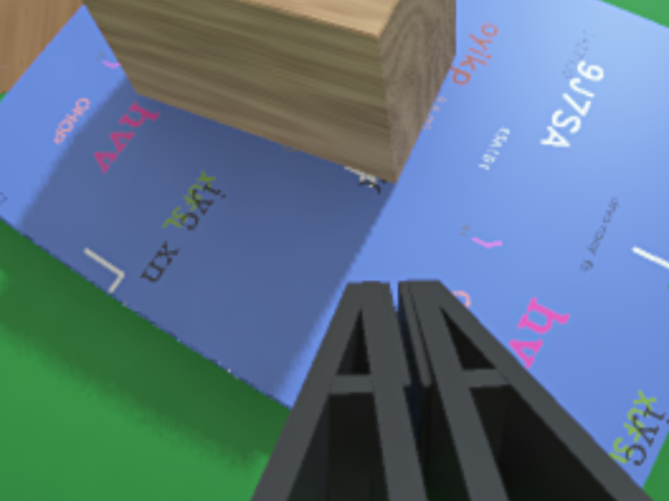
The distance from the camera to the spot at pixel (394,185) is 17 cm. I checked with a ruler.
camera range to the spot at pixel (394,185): 17 cm.
